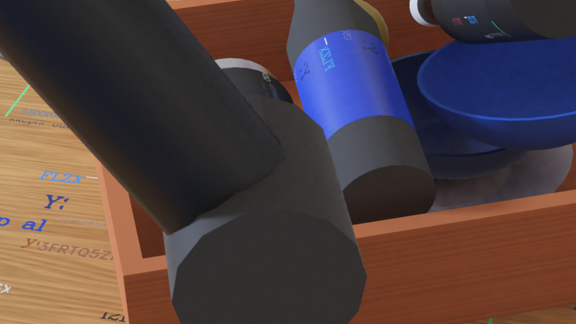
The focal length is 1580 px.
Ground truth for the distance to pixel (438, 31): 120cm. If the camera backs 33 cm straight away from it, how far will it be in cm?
That comes to 153 cm.
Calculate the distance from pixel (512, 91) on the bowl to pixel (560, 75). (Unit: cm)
3.4 cm
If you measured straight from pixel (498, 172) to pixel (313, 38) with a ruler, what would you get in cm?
It comes to 17.2 cm.
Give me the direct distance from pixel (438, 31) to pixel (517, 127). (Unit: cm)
It comes to 24.6 cm.
